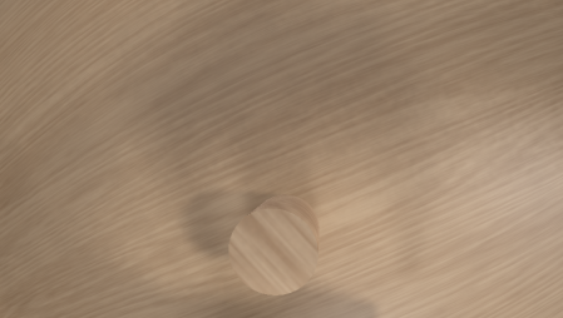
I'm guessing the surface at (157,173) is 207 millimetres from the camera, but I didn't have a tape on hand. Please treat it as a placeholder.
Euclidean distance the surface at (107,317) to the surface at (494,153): 237 millimetres
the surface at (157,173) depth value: 172 millimetres
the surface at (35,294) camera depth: 186 millimetres
